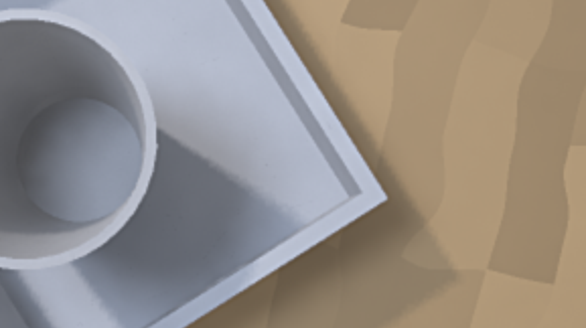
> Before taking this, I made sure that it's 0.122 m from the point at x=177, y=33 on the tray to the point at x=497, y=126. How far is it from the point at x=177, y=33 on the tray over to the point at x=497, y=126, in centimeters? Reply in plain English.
Based on your figure, 12.2 centimetres.
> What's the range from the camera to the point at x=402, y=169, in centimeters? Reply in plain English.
Depth: 32 centimetres.
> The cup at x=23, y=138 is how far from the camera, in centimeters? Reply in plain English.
That's 30.8 centimetres.
